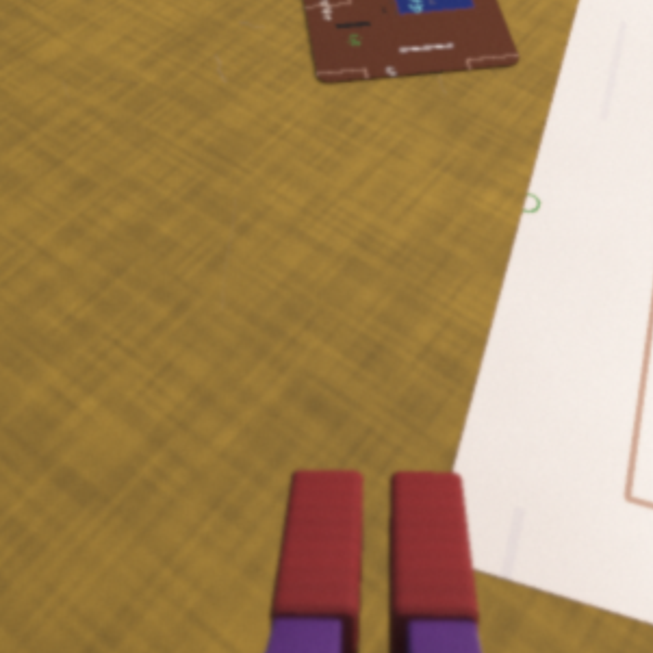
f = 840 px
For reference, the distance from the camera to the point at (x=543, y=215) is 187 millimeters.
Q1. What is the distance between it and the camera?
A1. 187 millimeters

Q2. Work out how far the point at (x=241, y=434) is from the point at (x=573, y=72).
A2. 129 millimeters

